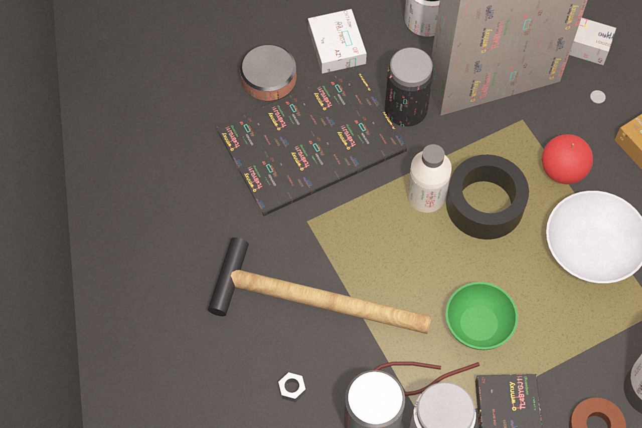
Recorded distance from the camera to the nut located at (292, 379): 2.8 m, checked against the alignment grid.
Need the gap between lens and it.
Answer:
2.8 m.
